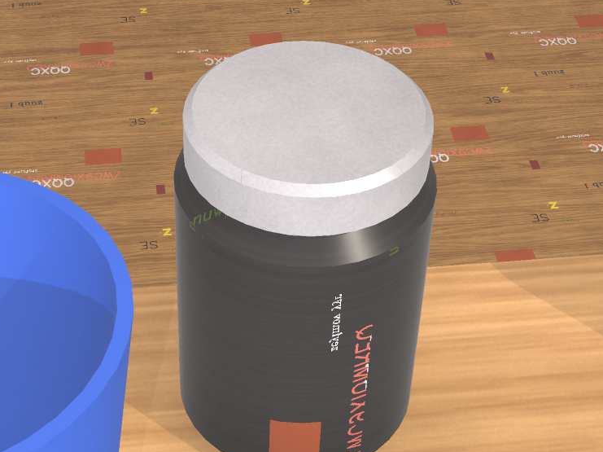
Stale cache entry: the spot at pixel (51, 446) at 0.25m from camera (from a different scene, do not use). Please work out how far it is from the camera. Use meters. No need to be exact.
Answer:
0.24m
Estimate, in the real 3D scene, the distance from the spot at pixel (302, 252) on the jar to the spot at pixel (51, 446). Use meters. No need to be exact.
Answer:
0.09m
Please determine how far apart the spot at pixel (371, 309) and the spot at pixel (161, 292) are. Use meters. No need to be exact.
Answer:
0.1m
